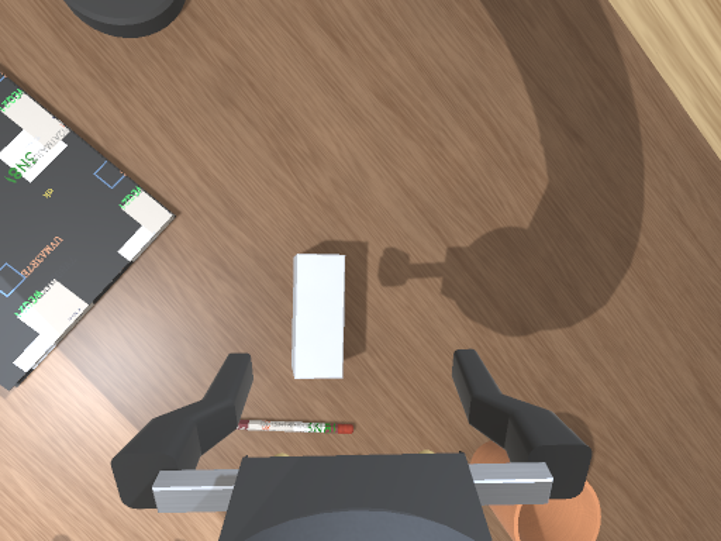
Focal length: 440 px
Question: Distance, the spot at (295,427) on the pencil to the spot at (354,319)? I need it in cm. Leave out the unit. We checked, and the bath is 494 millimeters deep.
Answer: 9.4

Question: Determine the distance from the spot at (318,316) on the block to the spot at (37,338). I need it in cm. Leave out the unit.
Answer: 19.3

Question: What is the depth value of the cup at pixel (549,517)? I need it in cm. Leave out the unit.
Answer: 33

